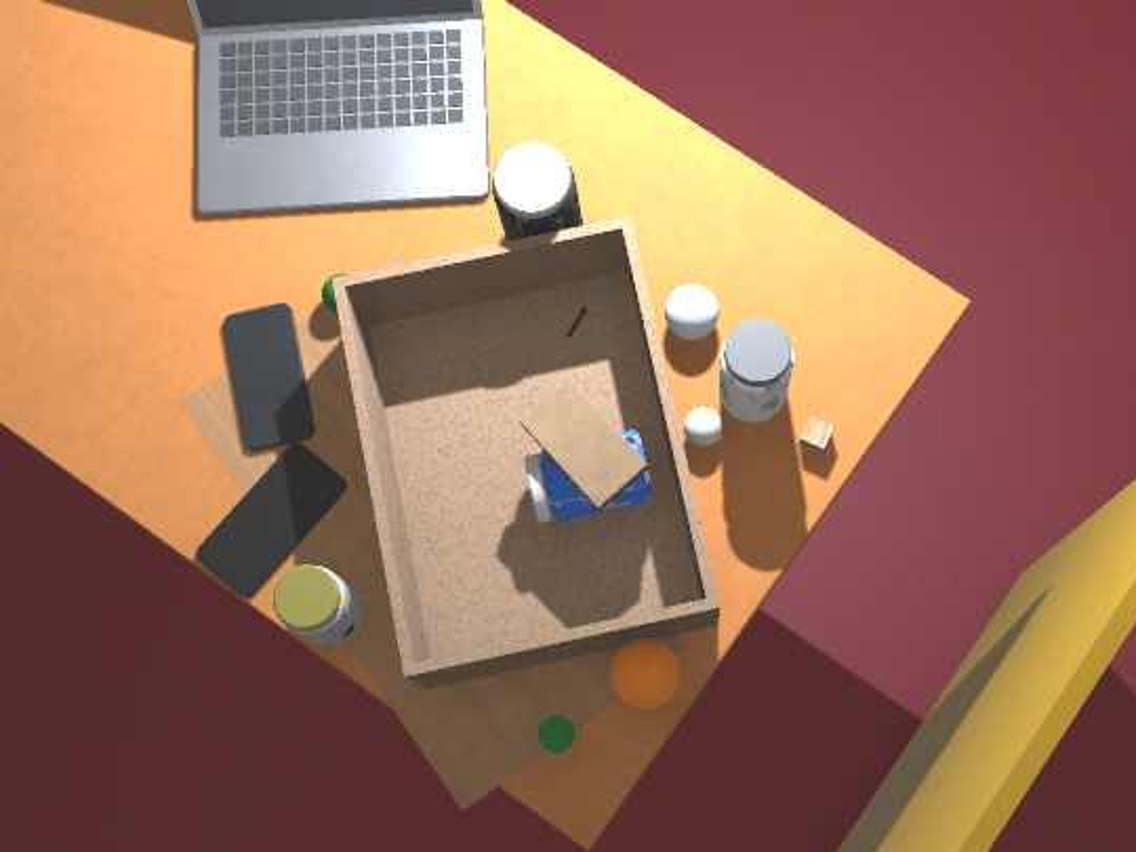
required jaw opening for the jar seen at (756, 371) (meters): 0.07
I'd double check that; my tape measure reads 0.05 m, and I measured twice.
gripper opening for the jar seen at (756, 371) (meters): 0.05
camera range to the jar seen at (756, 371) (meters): 1.1
